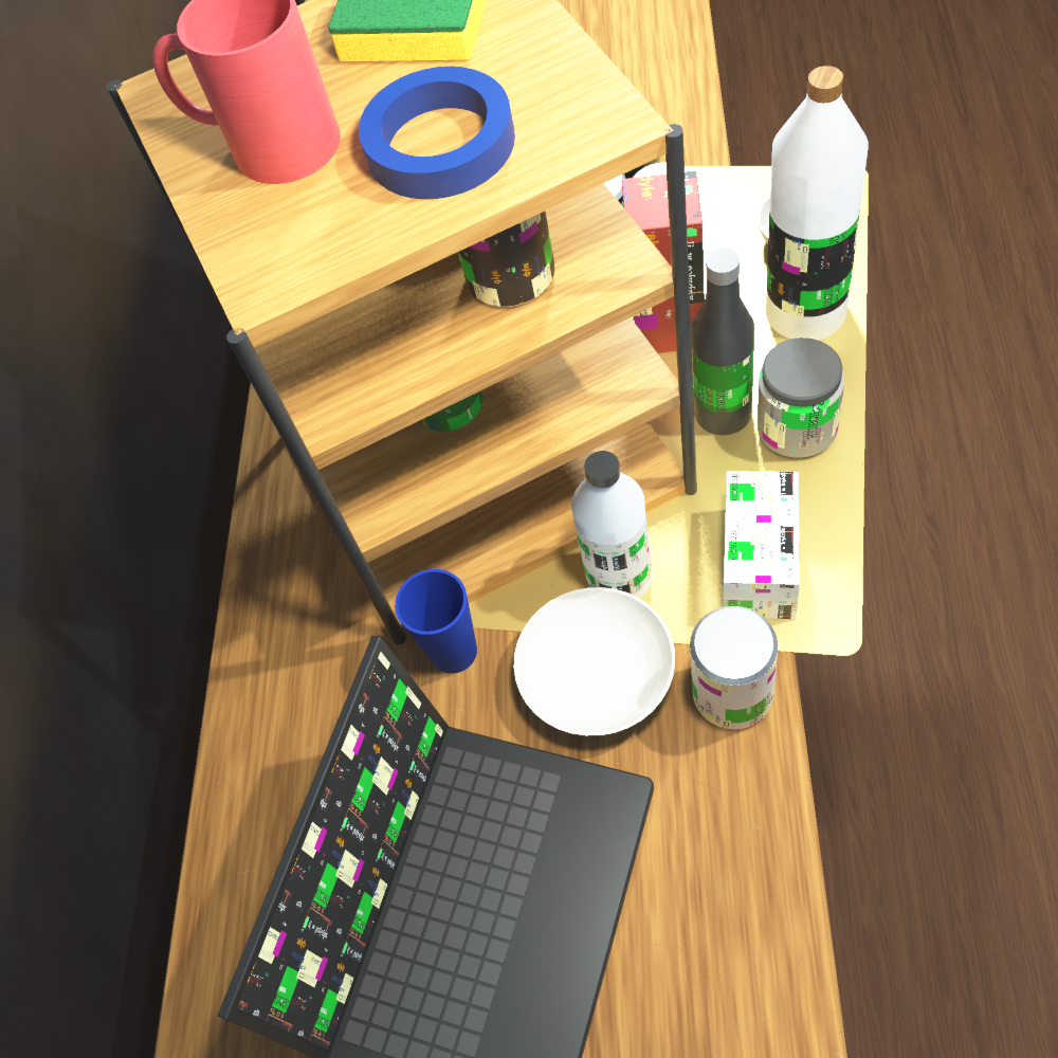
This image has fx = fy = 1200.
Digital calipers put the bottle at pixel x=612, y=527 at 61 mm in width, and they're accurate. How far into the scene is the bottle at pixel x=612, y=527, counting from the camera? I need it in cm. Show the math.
Real span = 6.1 cm (from the question)
Edges: (577, 529), (645, 521)
Apparent span = √((645 - 577)² + (529 - 521)²) = 68 px
Depth = focal length · real span / apparent span = 1200 · 6.1 / 68 = 107.6 cm
